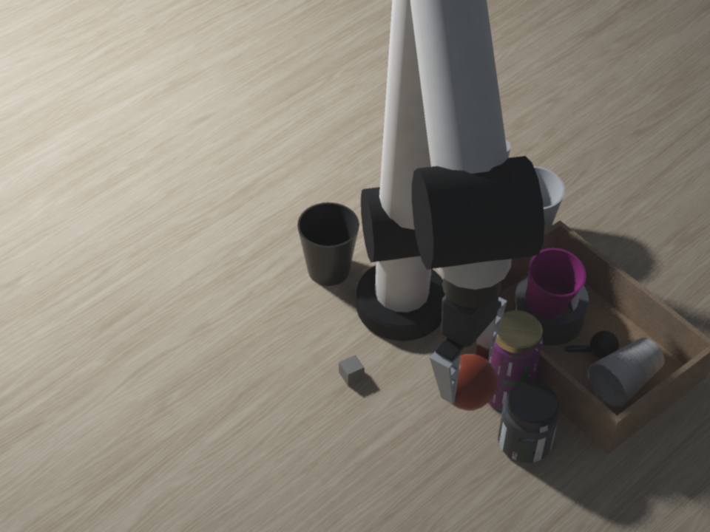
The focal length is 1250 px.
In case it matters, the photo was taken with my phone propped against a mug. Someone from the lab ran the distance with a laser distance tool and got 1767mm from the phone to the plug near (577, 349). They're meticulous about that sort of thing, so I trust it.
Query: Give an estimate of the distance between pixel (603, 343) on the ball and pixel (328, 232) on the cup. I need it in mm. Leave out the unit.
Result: 436
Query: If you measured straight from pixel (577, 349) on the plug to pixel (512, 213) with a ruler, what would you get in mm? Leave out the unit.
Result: 626
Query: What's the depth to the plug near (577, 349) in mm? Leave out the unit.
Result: 1767
